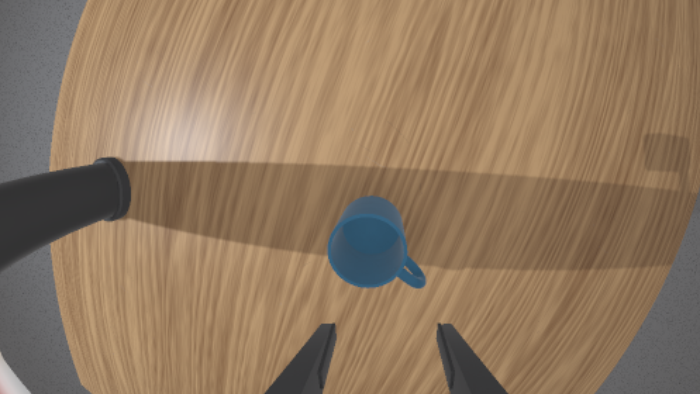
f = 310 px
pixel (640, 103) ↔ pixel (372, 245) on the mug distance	39 centimetres.
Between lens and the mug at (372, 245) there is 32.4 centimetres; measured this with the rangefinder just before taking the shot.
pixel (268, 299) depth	35.7 centimetres.
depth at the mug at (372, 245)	32.4 centimetres.
